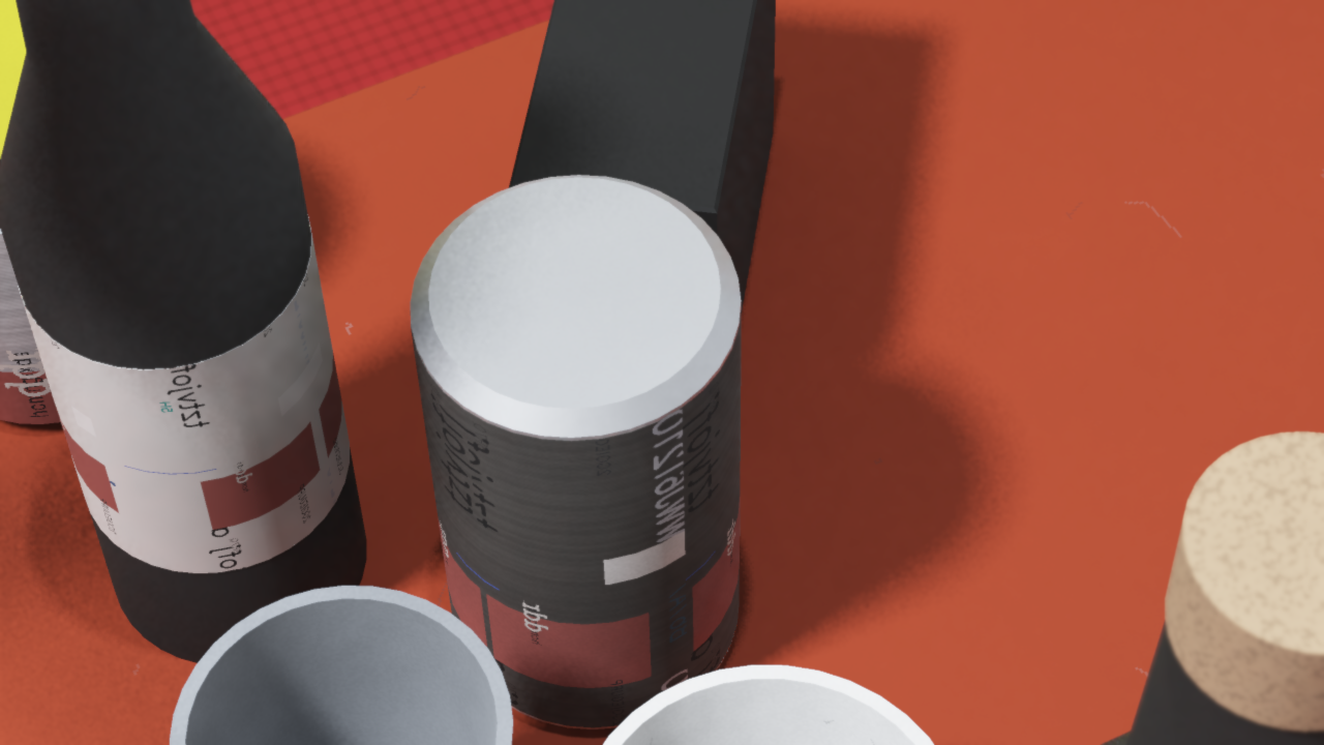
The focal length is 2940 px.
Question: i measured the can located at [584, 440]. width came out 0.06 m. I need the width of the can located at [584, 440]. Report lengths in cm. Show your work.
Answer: Actual size ≈ 6.0 cm (as stated)
There's nothing to calculate: the width is 6.0 cm.
